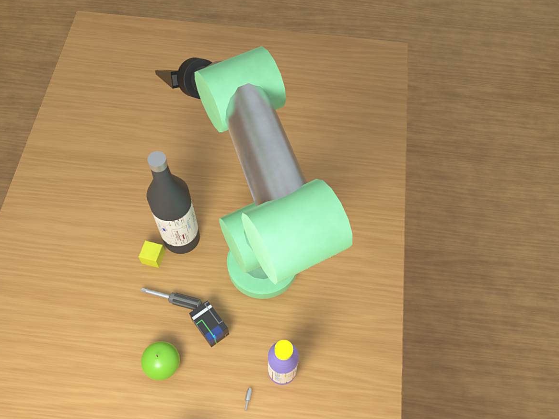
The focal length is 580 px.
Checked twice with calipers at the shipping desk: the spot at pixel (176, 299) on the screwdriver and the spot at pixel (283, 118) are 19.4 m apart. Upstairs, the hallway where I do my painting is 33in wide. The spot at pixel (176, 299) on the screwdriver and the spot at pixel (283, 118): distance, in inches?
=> About 19.4in, going by the photo. Is 19.4 m a typo?
